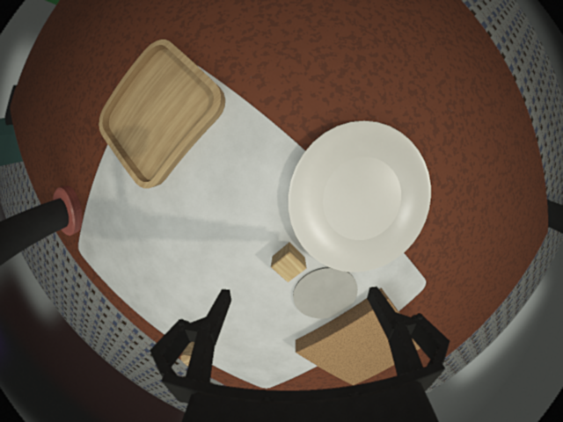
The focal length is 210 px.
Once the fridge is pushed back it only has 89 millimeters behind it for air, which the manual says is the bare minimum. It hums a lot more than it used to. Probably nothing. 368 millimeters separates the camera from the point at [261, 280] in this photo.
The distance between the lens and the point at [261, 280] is 368 millimeters.
